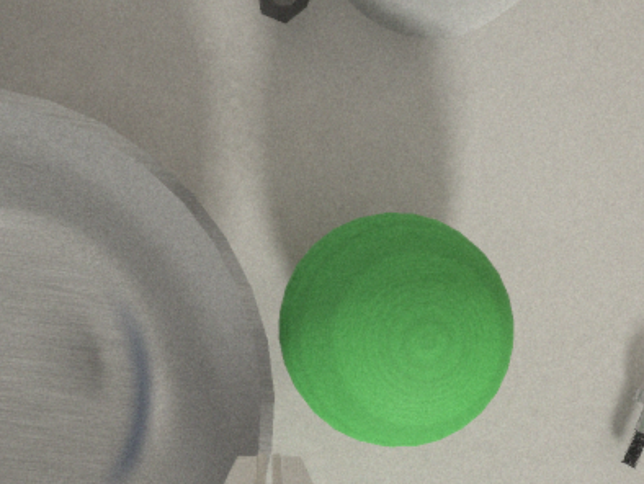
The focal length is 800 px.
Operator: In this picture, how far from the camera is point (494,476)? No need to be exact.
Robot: 0.23 metres
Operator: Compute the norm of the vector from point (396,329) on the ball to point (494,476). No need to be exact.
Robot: 0.09 metres
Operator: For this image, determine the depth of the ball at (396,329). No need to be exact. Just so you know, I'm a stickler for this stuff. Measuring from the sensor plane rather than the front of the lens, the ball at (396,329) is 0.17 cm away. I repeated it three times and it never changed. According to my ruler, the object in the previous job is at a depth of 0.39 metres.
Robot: I think there's been a mix-up: it looks like 0.17 metres, not 0.17 cm.
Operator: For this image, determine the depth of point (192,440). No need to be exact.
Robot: 0.2 metres
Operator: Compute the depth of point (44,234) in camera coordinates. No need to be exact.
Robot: 0.2 metres
